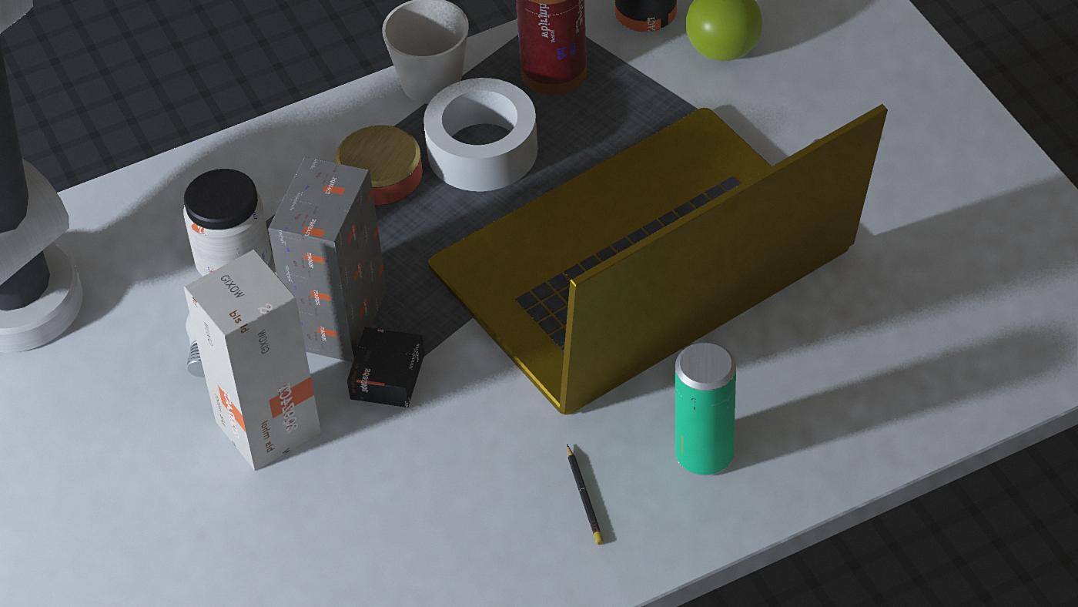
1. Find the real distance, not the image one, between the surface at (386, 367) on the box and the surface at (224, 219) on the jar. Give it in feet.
0.7
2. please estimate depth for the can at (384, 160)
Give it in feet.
8
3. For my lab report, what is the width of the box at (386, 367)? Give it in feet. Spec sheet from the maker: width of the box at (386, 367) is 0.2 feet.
0.2
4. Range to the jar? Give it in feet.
7.4
